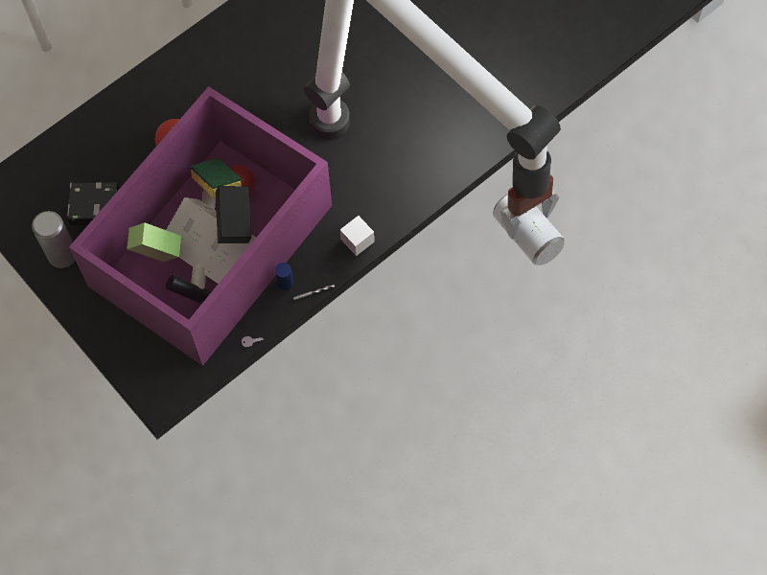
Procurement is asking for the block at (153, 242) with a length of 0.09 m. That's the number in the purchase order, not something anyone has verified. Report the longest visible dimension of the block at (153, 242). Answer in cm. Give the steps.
Depth ~ 263.5 cm
Endpoints: (128, 233), (179, 251)
Size in pixels = sqrt((179 - 128)**2 + (251 - 233)**2) = 54 px
Focal length ~ 1530 px
True size = depth * size in pixels / focal length = 263.5 * 54 / 1530 = 9.3 cm
